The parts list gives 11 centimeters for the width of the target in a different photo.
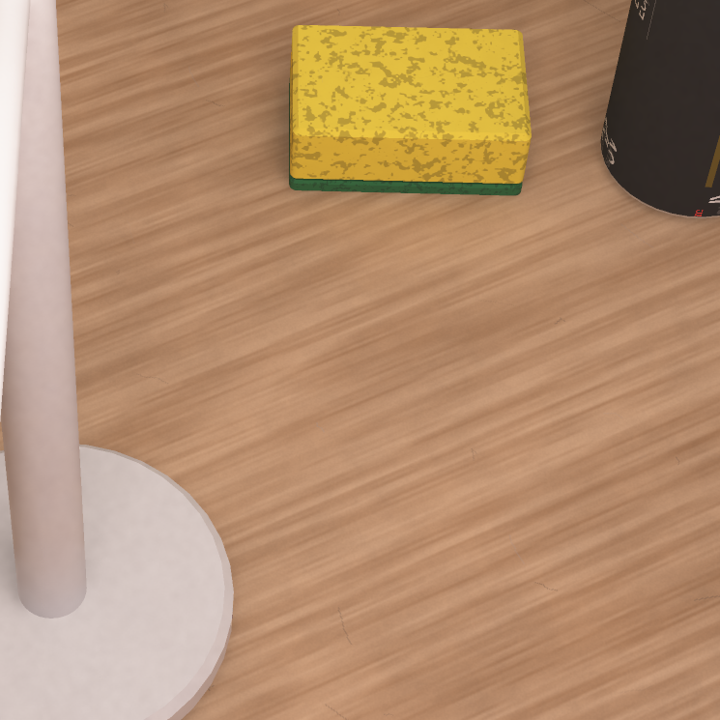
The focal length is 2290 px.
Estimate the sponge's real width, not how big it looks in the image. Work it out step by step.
Depth ≈ 84.4 cm
Opposite edges: (289, 107), (529, 113)
Size in the image = √((529 - 289)² + (113 - 107)²) = 240 px
Physical size = depth · size in the image / focal length = 84.4 · 240 / 2290 = 8.8 cm
